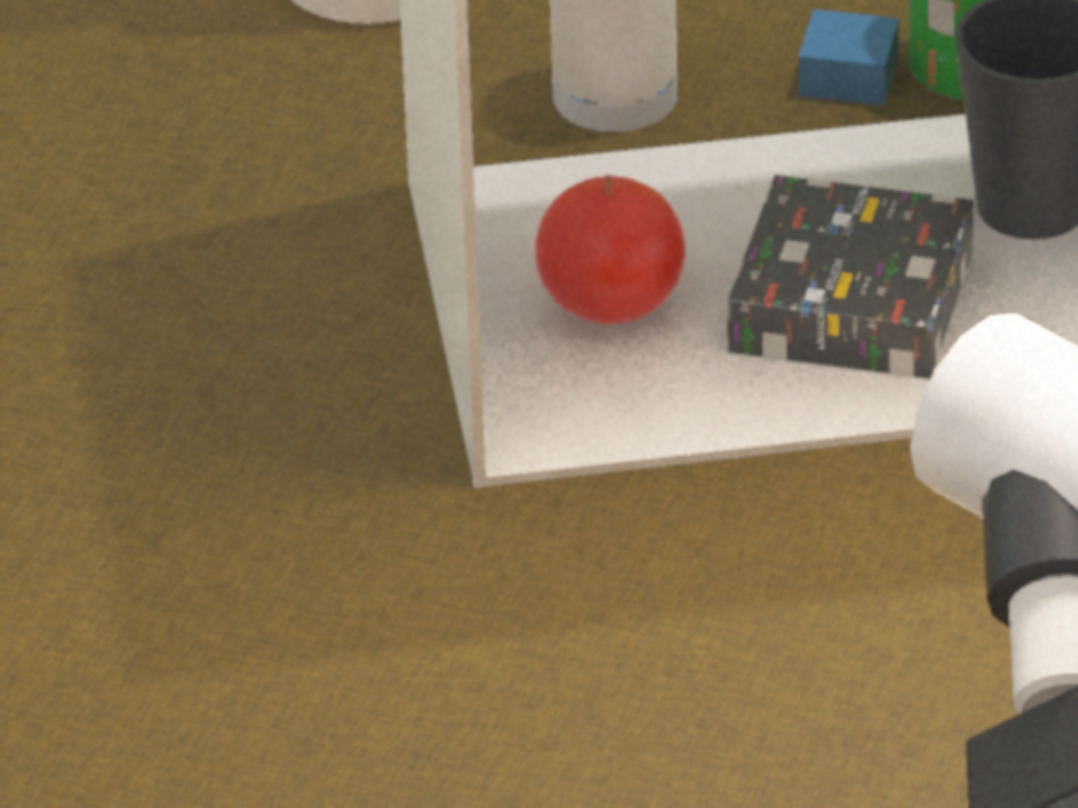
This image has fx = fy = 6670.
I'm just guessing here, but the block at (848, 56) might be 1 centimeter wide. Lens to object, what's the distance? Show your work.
Actual span ~ 4.7 cm
Edges: (800, 52), (896, 62)
Apparent span = sqrt((896 - 800)**2 + (62 - 52)**2) = 97 px
Distance = focal length * actual span / apparent span = 6670 * 4.7 / 97 = 323.2 cm
